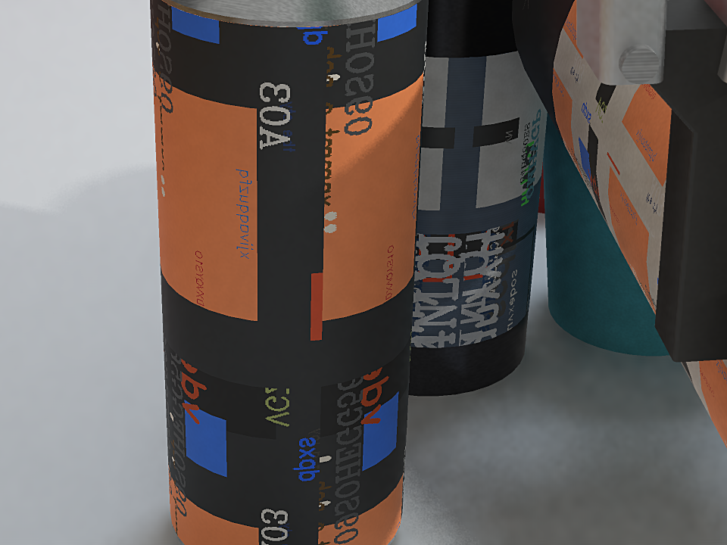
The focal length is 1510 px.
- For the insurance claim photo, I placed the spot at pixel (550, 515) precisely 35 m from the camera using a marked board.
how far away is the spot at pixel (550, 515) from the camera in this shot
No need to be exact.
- It looks closer to 35 cm, so I'd double-check that 35 m.
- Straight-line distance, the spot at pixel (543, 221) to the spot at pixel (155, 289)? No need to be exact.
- ~13 cm.
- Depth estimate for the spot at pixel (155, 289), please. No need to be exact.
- ~44 cm.
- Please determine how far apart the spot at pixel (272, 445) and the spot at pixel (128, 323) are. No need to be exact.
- ~13 cm.
